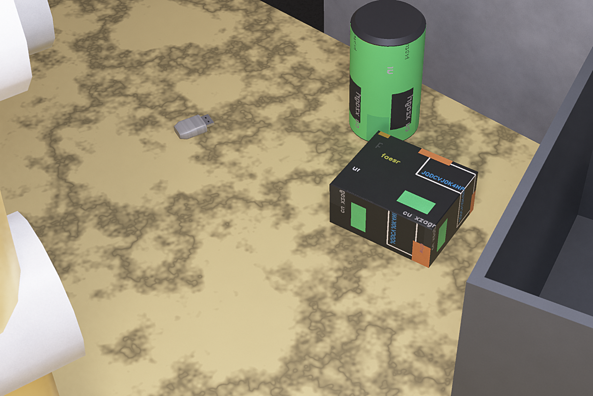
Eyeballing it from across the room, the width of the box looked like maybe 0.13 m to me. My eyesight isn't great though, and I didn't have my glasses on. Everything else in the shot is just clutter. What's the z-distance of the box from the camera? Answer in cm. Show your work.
Physical span ≈ 11.1 cm
Edge pixels: (343, 168), (461, 223)
Apparent span = sqrt((461 - 343)^2 + (223 - 168)^2) = 130 px
Focal length ≈ 1070 px
Depth = focal length * physical span / apparent span = 1070 * 11.1 / 130 = 91.4 cm
